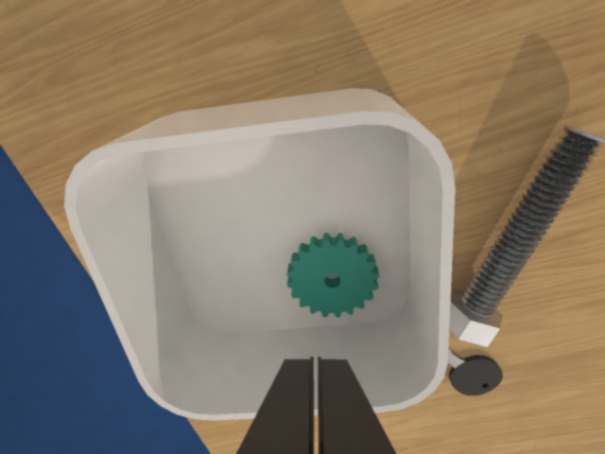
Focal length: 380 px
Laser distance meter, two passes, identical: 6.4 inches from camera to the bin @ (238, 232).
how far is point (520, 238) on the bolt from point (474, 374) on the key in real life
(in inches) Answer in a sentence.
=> I get 3.3 inches.
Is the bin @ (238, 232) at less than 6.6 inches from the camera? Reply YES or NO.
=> YES
